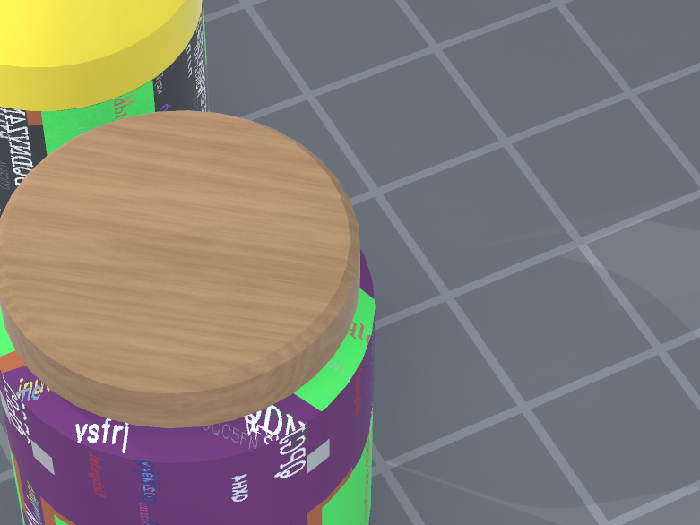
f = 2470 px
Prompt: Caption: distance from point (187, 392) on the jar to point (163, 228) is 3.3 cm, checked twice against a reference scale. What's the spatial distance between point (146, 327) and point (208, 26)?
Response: Straight line: 18.8 cm.

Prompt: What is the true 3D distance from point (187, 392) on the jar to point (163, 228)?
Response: It comes to 3.3 cm.

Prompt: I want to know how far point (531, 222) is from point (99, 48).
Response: 12.3 cm

